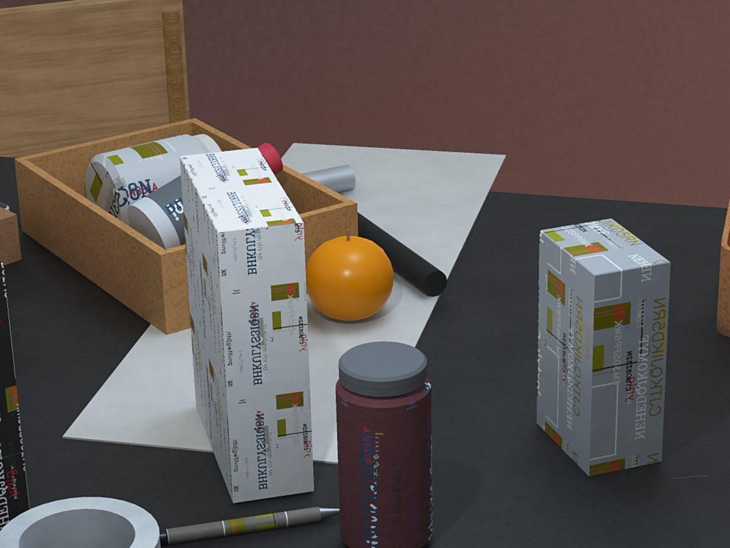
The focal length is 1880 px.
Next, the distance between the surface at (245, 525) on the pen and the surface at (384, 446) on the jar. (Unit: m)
0.14 m
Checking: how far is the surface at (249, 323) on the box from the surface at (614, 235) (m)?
0.28 m
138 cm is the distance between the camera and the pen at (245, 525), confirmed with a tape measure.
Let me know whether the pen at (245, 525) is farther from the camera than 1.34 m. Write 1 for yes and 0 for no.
1
